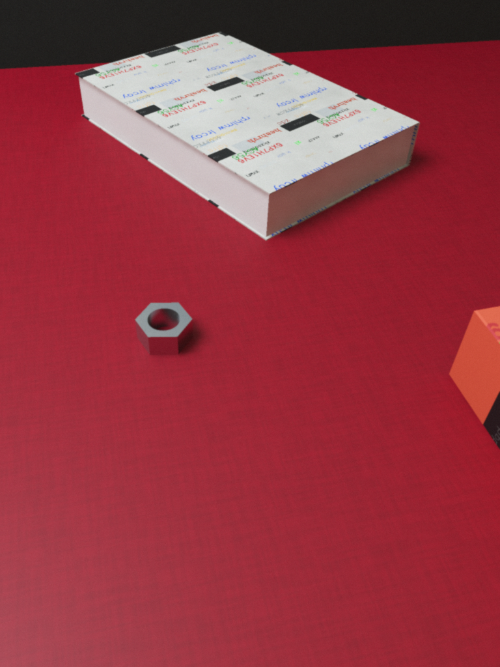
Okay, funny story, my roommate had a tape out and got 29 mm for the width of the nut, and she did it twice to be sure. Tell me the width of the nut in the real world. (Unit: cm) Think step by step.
Physical size ~ 2.9 cm (given)
There's nothing to calculate: the width is 2.9 cm.
